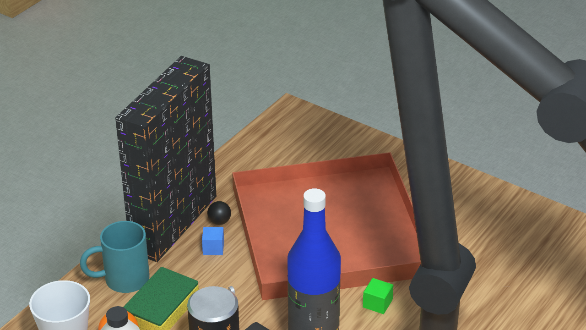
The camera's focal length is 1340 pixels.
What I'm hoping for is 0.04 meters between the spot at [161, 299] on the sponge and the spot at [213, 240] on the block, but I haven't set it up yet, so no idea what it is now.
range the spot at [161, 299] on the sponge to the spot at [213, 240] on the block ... 0.16 meters.
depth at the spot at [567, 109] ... 1.58 meters.
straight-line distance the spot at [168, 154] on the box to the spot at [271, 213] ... 0.25 meters.
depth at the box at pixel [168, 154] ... 2.1 meters.
